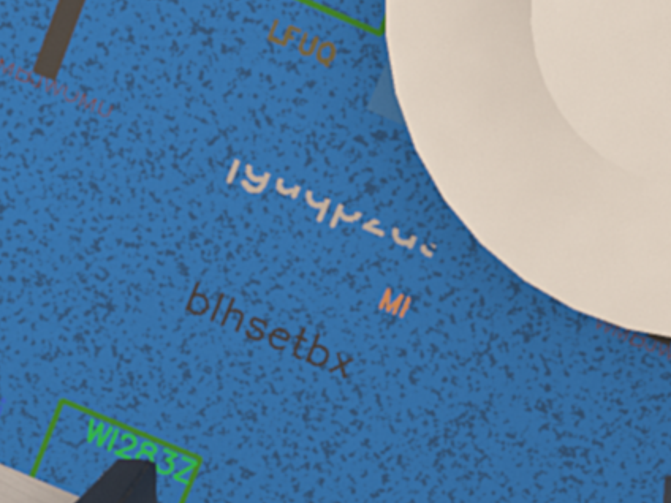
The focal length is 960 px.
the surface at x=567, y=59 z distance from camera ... 0.209 m
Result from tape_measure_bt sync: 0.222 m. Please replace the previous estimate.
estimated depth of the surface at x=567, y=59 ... 0.222 m
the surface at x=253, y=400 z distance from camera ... 0.25 m
